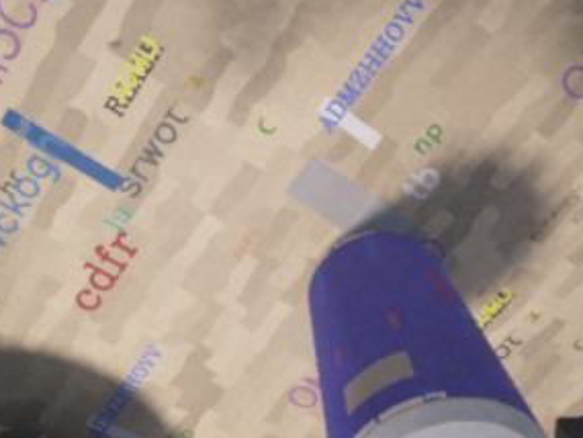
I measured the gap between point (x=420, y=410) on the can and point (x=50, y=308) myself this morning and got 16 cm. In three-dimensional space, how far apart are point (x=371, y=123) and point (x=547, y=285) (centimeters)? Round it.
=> Roughly 10 cm.
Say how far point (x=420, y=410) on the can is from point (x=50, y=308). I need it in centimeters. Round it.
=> 16 cm.
